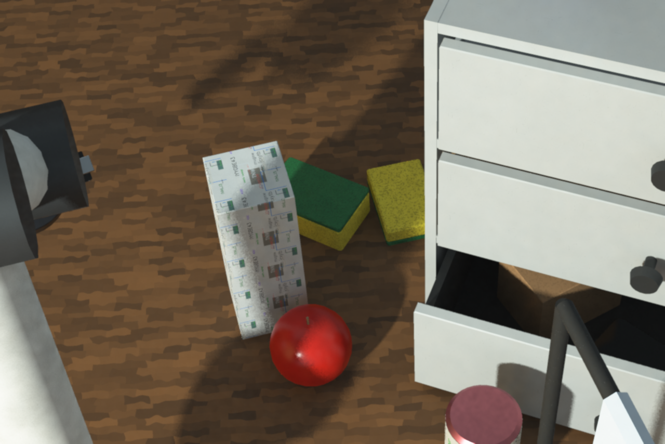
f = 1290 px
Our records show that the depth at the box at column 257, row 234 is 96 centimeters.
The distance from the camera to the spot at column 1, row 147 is 61.6 centimeters.
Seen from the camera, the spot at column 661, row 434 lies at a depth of 93.9 centimeters.
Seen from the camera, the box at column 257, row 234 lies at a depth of 96 centimeters.
